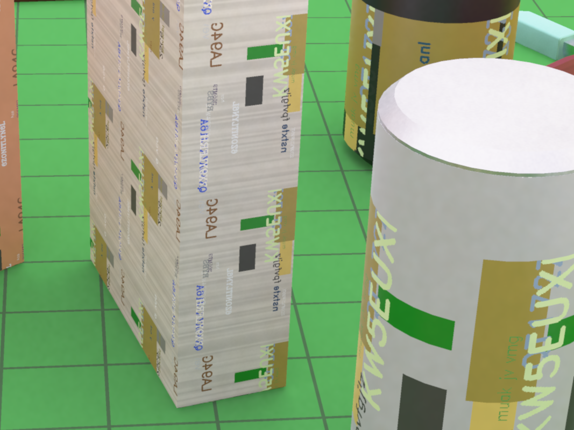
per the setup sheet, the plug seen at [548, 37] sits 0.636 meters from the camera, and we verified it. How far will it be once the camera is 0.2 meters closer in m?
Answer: 0.436 meters.
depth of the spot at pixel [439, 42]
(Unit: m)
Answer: 0.509 meters.
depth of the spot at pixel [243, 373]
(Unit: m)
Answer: 0.418 meters.
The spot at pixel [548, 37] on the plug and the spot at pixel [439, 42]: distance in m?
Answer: 0.14 meters.
